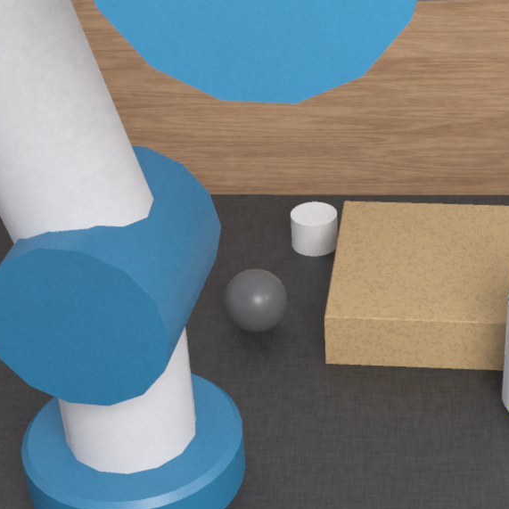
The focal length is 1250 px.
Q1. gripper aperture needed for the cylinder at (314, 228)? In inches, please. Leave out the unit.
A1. 1.3

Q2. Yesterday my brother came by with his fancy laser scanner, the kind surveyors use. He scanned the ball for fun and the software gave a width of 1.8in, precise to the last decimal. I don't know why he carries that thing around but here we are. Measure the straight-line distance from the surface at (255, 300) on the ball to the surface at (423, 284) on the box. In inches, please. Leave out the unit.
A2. 4.8

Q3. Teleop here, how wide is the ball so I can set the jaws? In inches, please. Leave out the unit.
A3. 1.8

